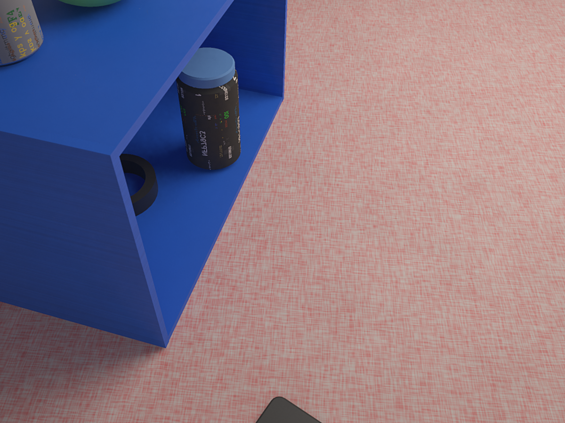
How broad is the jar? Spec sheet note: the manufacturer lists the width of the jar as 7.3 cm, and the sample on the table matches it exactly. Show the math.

Physical size ≈ 7.3 cm, as given
No estimate is needed, so the answer is 7.3 cm.
